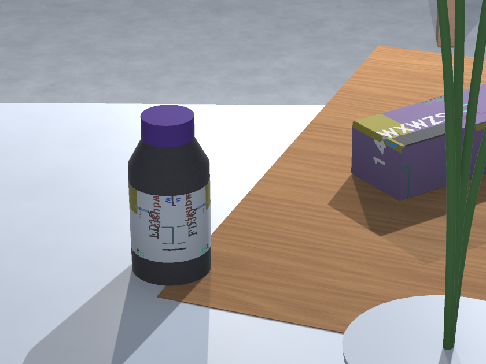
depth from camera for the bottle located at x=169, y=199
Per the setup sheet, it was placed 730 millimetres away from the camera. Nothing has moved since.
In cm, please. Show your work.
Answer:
Depth ≈ 73.0 cm (your figure)
No estimate is needed, so the answer is 73.0 cm.
